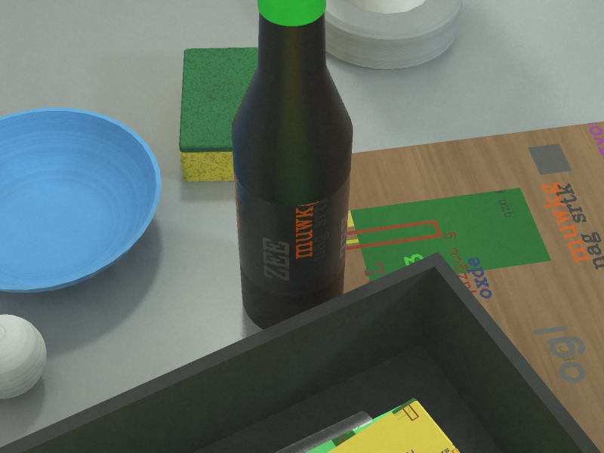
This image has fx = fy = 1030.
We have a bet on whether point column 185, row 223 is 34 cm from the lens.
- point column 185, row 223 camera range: 65 cm
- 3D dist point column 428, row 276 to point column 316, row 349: 7 cm
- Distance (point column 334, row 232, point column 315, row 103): 9 cm
